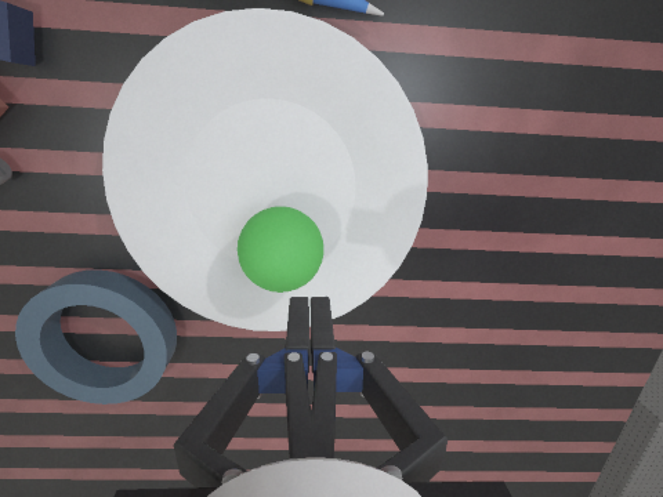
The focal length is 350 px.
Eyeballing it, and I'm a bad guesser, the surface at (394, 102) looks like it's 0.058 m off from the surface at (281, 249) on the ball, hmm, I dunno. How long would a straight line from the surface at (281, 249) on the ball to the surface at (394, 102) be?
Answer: Around 0.112 m, point to point.
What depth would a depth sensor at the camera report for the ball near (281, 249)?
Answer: 0.202 m from the camera.
